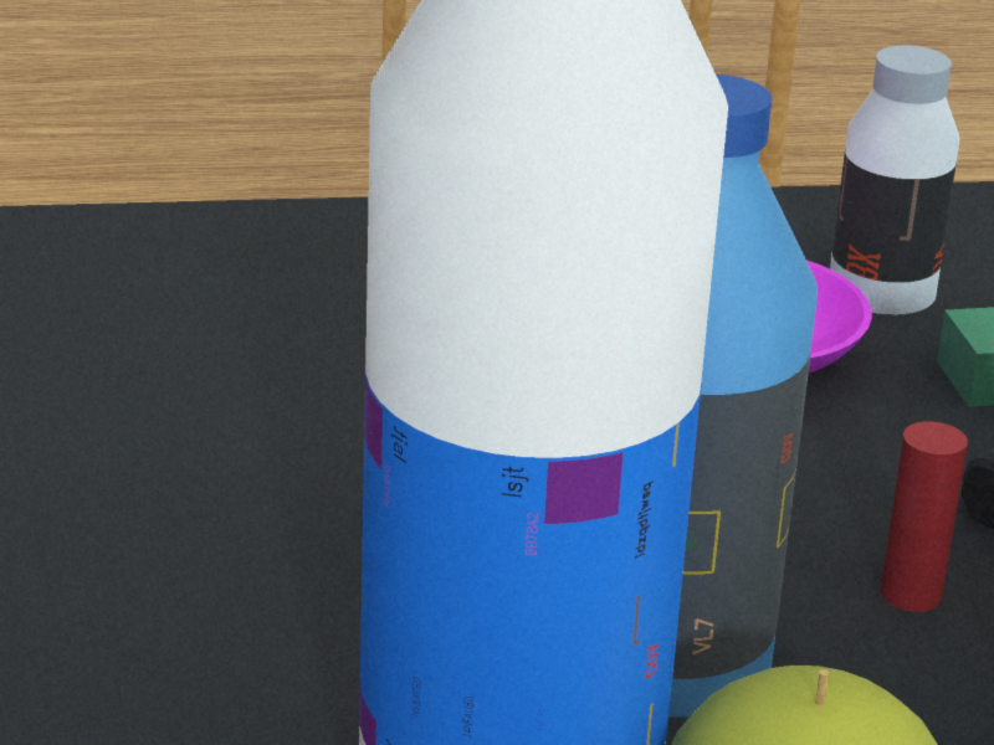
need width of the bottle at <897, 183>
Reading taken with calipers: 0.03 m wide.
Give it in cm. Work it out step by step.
Real span ≈ 3.0 cm (given)
So the width is 3.0 cm.
